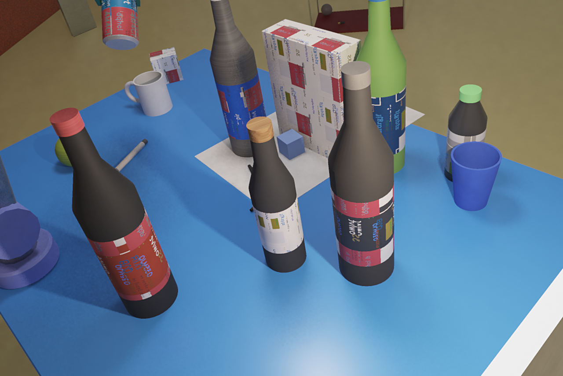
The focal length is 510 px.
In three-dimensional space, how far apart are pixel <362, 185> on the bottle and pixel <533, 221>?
About 316mm

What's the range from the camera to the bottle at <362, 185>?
About 567mm

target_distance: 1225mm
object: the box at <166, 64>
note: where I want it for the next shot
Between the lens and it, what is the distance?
About 1197mm

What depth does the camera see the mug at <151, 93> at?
About 1079mm

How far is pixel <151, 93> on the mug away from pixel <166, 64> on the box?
About 148mm

